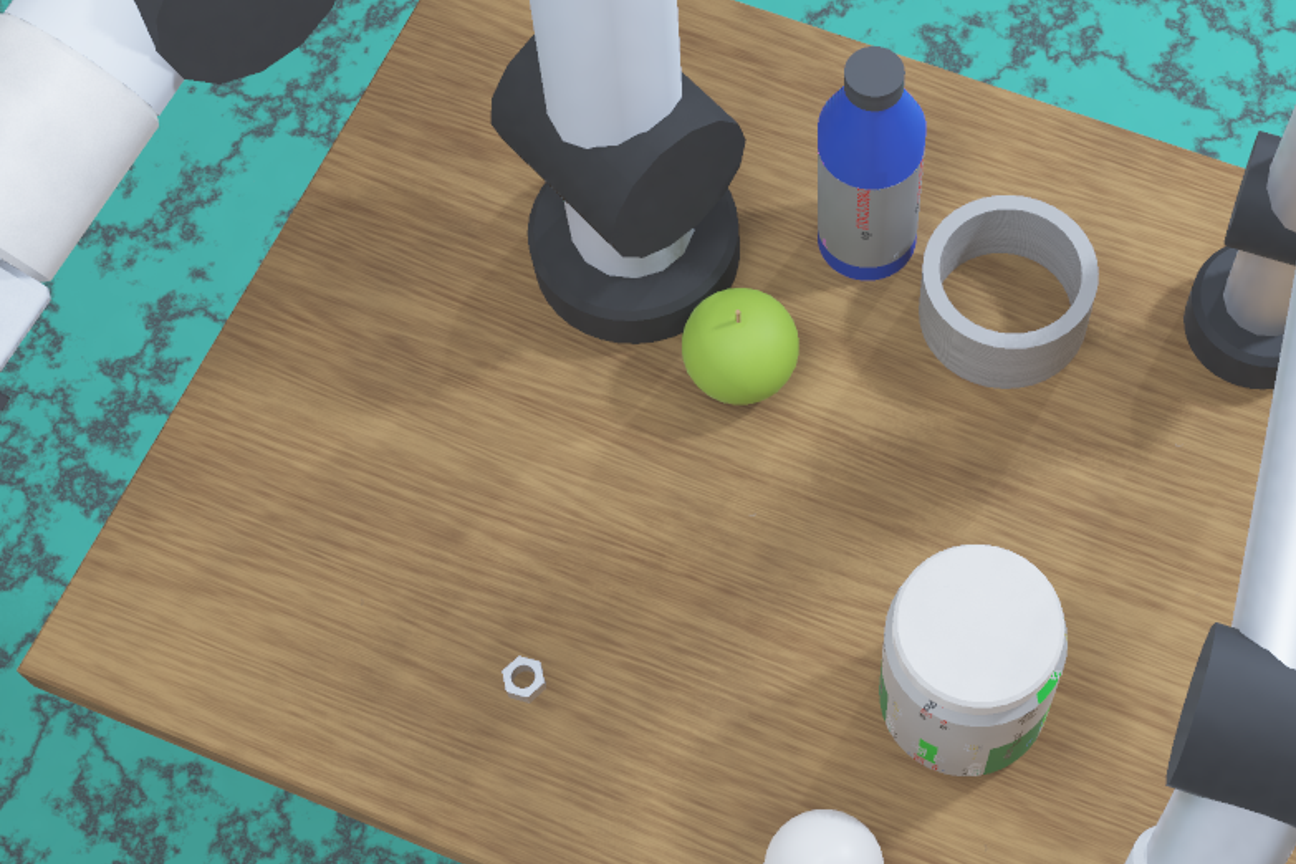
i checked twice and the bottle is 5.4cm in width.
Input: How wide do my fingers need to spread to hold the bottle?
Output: 5.4cm
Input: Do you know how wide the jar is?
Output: roughly 8.3cm
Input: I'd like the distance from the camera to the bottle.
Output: roughly 103.6cm
